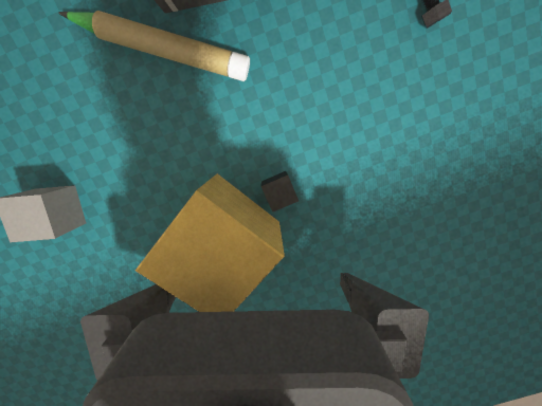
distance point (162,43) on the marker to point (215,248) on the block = 0.115 m
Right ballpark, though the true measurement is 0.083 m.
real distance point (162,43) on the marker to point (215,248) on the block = 0.083 m
